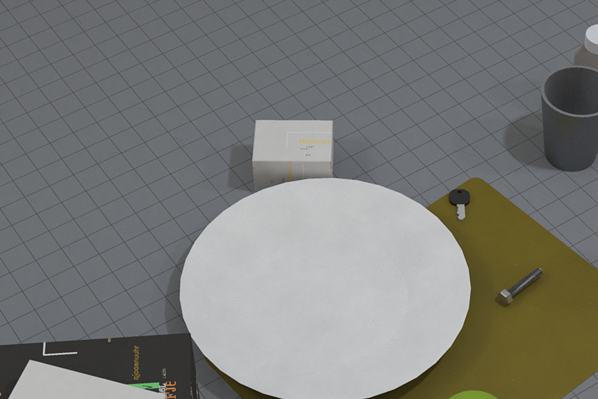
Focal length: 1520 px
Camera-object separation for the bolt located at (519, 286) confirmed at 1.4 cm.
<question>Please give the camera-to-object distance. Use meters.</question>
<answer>It looks closer to 1.35 m, so I'd double-check that 1.4 cm.</answer>
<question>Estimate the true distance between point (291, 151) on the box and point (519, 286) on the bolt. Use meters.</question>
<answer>0.25 m</answer>
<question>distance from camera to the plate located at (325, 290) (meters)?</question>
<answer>1.37 m</answer>
